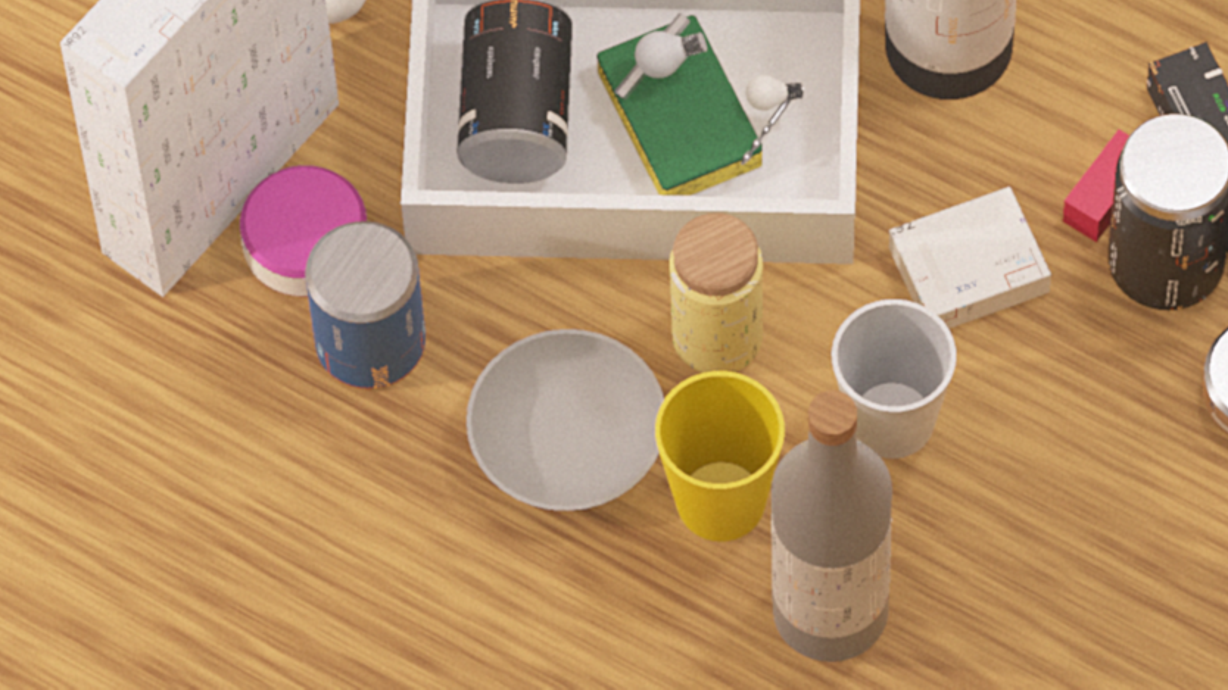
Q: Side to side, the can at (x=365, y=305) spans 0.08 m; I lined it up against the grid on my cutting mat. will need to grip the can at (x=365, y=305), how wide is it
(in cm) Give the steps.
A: Actual size = 8.0 cm (given)
Answer: 8.0 cm
